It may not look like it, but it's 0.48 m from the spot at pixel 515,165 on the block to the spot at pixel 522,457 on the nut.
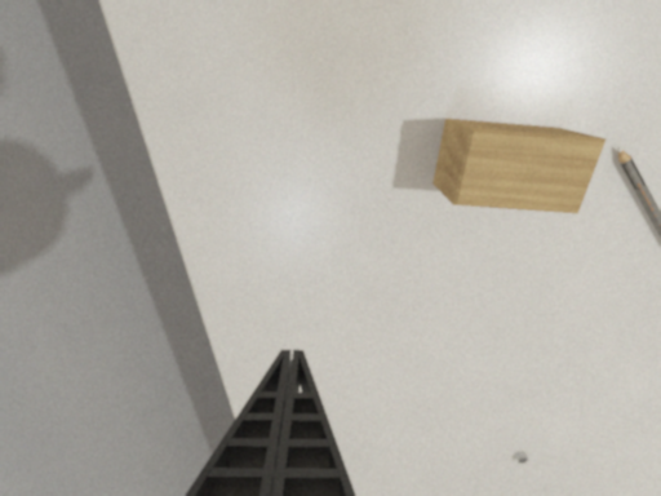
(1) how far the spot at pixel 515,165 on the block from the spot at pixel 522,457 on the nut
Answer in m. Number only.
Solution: 0.48
